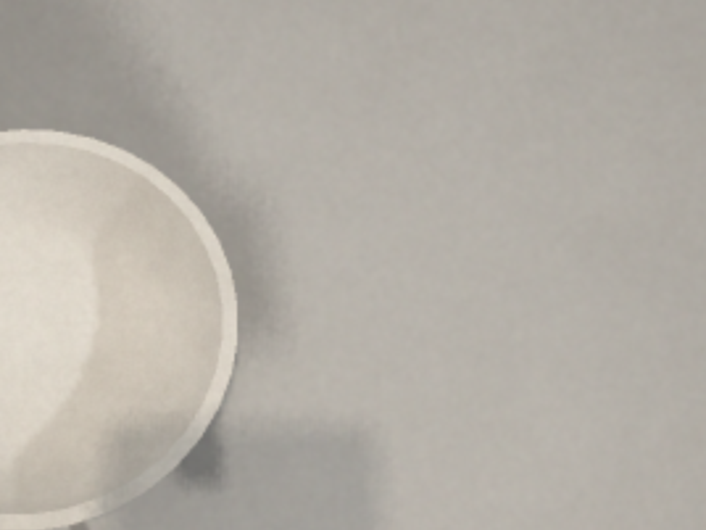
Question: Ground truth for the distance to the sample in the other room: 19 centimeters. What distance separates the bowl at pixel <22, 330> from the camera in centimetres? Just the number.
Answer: 16.2

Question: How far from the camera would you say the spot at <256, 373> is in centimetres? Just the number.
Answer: 17.6

